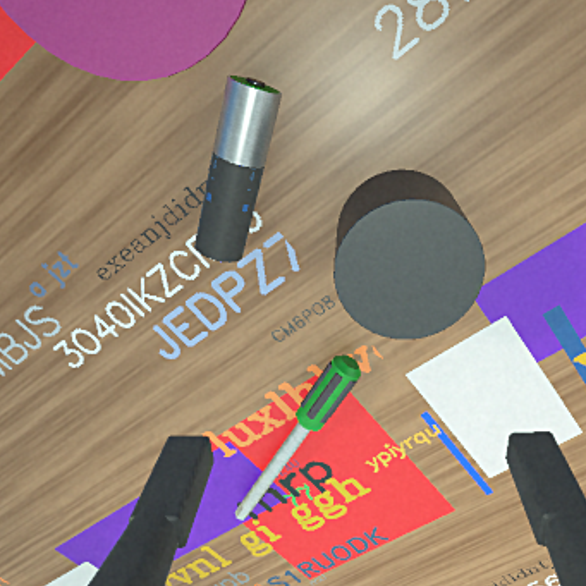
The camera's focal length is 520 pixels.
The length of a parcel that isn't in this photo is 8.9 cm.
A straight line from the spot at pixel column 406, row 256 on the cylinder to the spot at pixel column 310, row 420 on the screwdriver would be 11.3 cm long.
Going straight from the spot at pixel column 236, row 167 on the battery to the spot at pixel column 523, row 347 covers 16.2 cm.
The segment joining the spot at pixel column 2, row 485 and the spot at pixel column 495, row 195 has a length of 32.4 cm.
